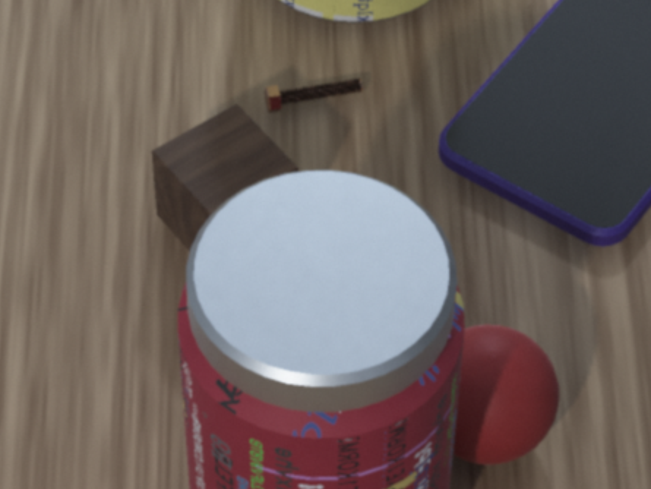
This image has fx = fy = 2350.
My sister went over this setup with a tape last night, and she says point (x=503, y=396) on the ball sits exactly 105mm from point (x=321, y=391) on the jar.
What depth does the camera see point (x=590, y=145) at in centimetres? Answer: 74.3 cm from the camera.
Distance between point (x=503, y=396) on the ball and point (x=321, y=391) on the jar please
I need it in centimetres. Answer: Based on your figure, 10.5 cm.
